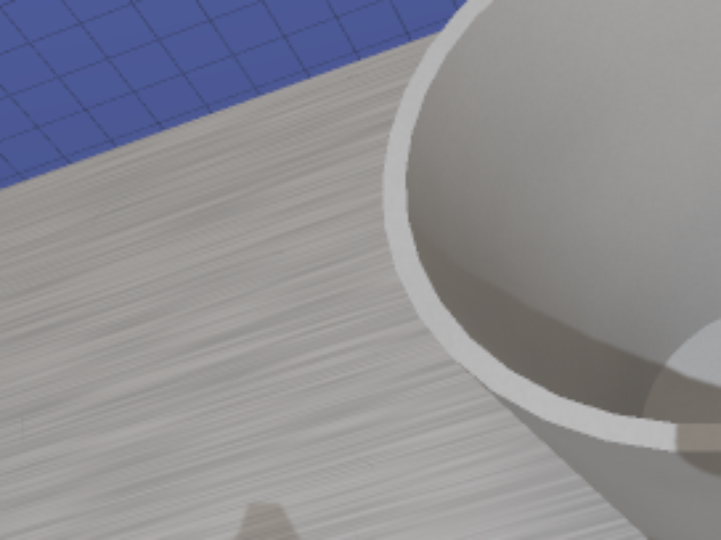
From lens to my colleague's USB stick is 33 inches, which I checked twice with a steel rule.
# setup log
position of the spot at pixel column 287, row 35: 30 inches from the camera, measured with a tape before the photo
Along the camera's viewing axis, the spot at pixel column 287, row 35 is 30 inches out.
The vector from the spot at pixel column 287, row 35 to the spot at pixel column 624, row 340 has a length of 21.7 inches.
